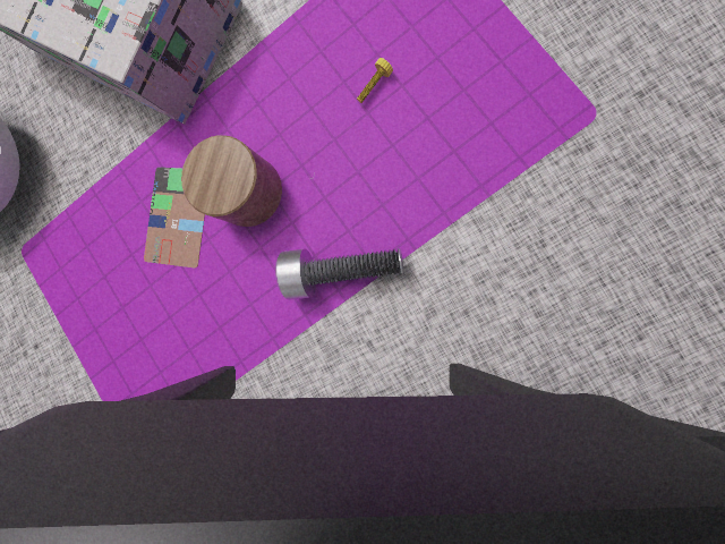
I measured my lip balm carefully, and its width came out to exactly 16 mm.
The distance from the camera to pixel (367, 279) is 308 mm.
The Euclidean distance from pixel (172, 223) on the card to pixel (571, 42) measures 353 mm.
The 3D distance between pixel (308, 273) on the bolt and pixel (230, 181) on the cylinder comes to 87 mm.
